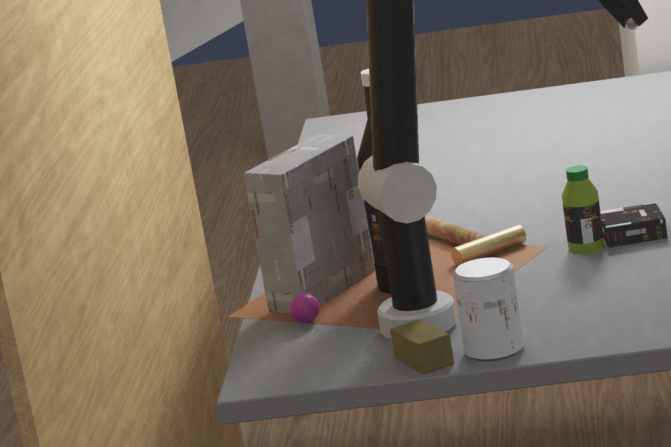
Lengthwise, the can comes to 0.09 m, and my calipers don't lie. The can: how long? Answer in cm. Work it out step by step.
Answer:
True size ~ 9.0 cm (given)
No estimate is needed, so the answer is 9.0 cm.
